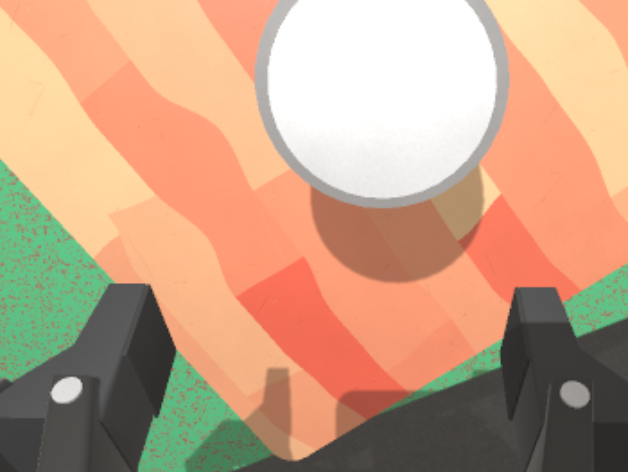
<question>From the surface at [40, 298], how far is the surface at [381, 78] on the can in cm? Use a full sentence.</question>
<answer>As the crow flies, the surface at [381, 78] on the can to the surface at [40, 298] is 23.9 centimeters.</answer>
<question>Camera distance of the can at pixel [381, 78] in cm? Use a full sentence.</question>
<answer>The depth at the can at pixel [381, 78] is 16.2 centimeters.</answer>
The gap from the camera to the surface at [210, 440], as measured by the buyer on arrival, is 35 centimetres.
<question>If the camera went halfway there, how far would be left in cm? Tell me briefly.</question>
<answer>That would be 17.5 centimeters.</answer>
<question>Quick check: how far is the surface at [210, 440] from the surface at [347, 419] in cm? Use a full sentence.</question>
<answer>The vector from the surface at [210, 440] to the surface at [347, 419] has a length of 7.4 centimeters.</answer>
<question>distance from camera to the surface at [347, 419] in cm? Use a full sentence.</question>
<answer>The z-distance from the camera to the surface at [347, 419] is 33.7 centimeters.</answer>
